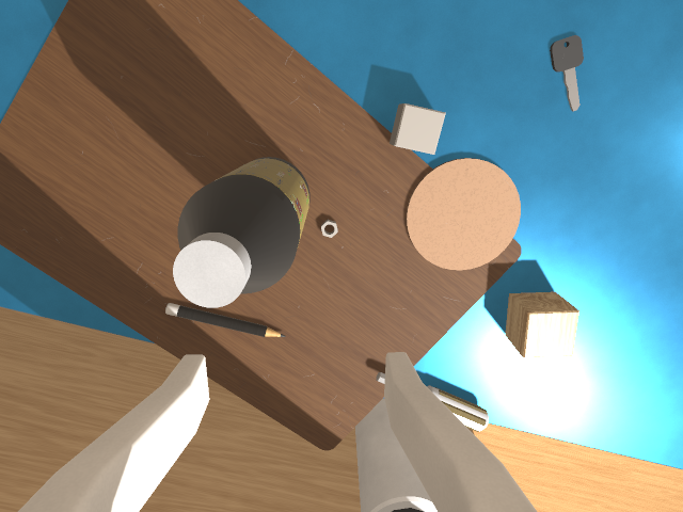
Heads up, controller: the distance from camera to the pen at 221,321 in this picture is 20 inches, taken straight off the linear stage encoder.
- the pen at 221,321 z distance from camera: 20 inches
